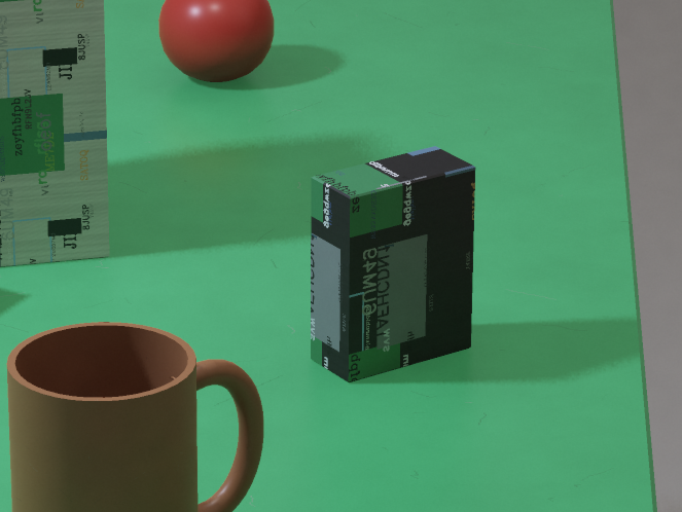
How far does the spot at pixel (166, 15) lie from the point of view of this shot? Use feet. 5.9 ft
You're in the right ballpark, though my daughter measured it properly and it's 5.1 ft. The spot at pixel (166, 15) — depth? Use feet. 5.1 ft
